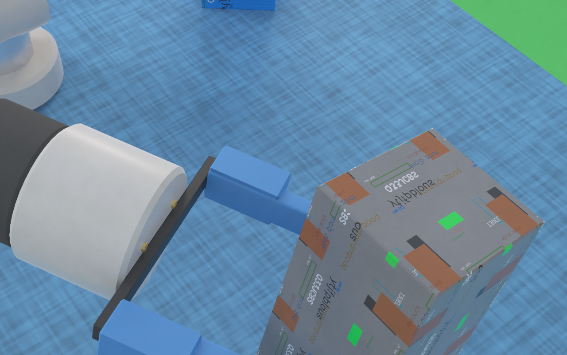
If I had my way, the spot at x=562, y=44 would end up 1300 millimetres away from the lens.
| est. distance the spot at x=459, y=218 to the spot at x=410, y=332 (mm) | 53 |
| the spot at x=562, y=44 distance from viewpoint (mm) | 1879 |
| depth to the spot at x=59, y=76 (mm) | 778 |
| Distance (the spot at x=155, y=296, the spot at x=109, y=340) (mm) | 266 |
